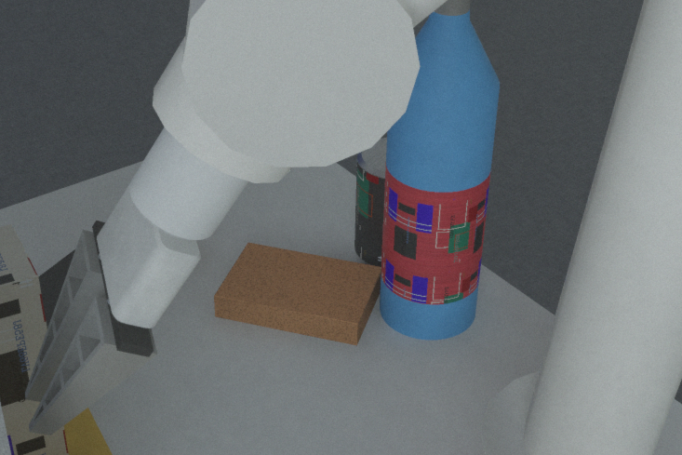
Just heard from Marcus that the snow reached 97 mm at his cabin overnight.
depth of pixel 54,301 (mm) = 1015
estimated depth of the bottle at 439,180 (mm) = 901
